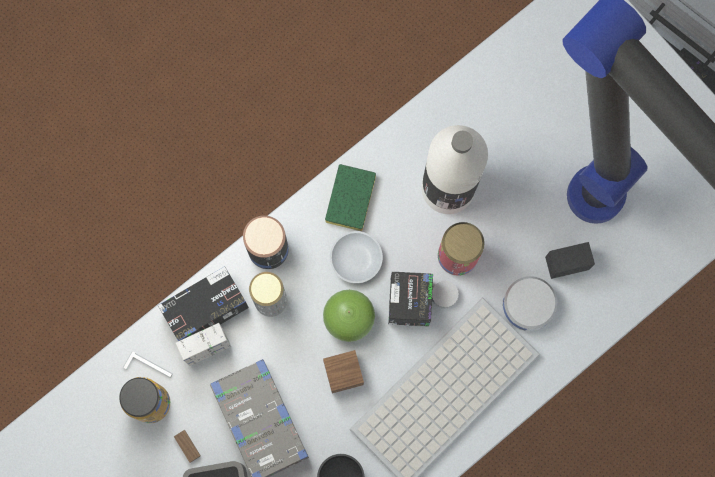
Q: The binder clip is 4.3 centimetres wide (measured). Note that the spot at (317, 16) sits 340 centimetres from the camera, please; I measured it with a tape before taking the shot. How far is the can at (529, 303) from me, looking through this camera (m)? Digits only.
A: 2.33
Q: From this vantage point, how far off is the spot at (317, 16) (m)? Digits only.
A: 3.4
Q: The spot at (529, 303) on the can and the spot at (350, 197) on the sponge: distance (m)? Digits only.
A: 0.34
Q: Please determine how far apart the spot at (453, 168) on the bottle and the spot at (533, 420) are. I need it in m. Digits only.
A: 1.23
